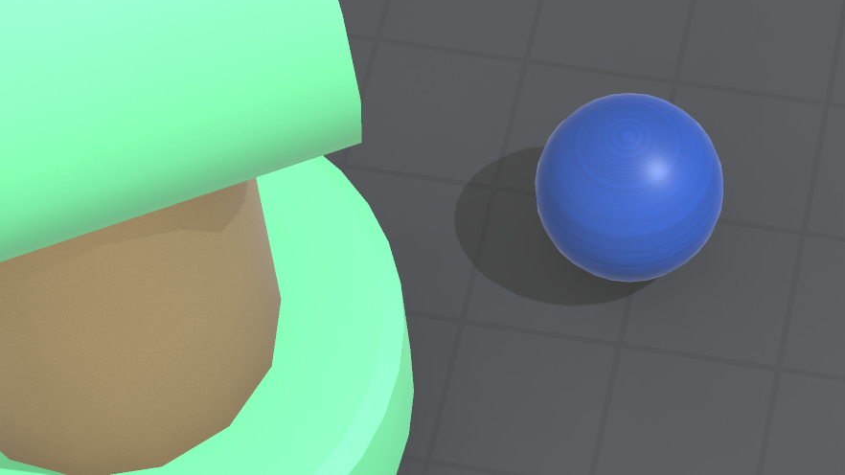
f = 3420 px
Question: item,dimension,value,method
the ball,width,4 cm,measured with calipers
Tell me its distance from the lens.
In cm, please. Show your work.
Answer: True size: about 4.0 cm (given)
Edges: (546, 145), (713, 229)
Size in pixels = sqrt((713 - 546)^2 + (229 - 145)^2) = 187 px
Depth = focal length * true size / size in pixels = 3420 * 4.0 / 187 = 73.2 cm
